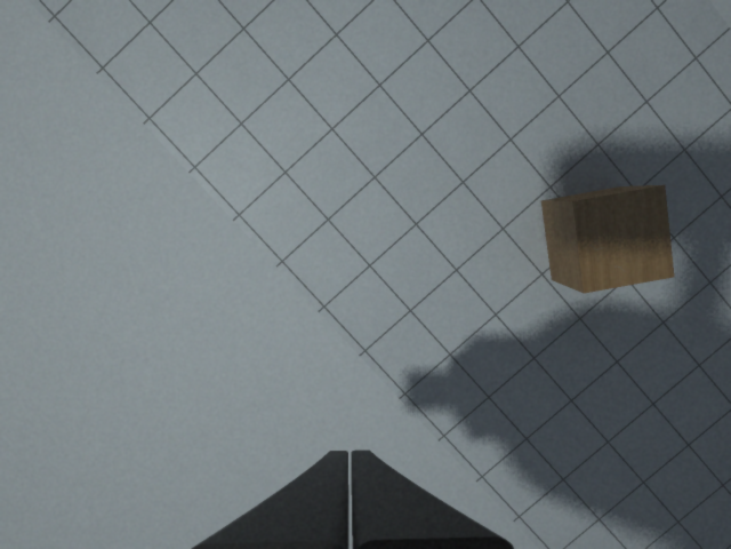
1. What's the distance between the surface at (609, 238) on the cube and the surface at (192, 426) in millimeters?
193 millimetres
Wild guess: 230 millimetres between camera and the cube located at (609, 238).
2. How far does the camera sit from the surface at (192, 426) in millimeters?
262 millimetres
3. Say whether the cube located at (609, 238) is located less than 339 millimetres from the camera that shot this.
Yes
